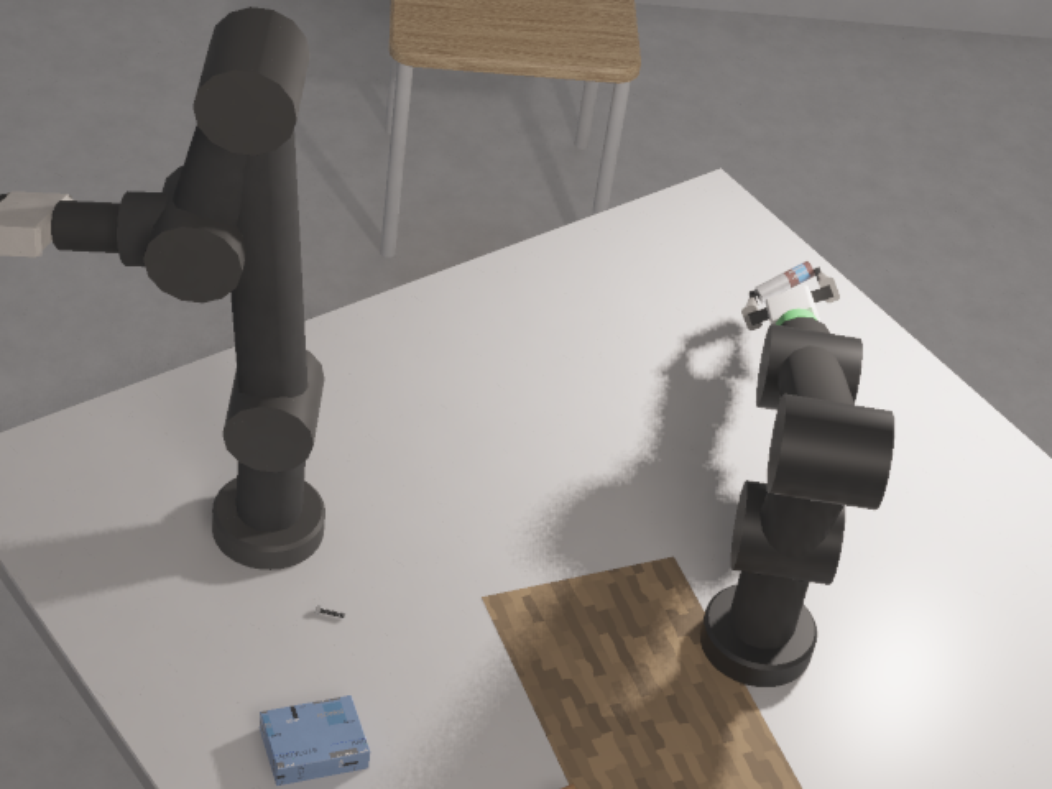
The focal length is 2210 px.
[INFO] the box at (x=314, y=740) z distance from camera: 2.1m
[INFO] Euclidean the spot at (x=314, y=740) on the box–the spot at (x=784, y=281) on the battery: 0.8m
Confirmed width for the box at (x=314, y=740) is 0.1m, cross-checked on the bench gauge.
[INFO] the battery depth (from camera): 2.8m
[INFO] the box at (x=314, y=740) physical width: 0.1m
